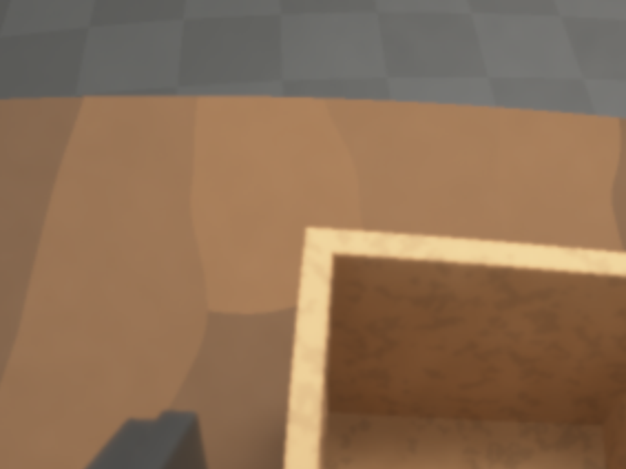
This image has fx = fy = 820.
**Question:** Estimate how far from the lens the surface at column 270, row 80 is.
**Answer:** 250 mm.

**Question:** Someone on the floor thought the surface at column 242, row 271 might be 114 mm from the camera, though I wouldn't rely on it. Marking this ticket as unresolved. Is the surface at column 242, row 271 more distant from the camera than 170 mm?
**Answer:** Yes.

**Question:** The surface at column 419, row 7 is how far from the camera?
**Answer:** 272 mm.

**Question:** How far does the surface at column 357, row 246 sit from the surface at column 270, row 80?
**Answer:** 129 mm.

